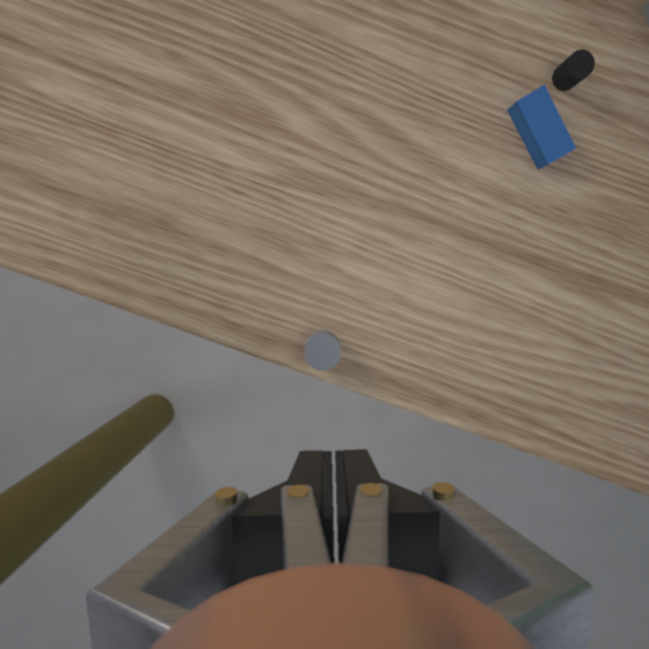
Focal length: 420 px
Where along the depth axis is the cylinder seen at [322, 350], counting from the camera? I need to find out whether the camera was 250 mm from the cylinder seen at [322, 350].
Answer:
Approximately 259 mm
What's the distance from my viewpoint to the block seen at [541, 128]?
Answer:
Approximately 250 mm
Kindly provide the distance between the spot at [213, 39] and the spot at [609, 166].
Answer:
Approximately 261 mm
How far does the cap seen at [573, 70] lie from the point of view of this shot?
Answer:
Approximately 243 mm
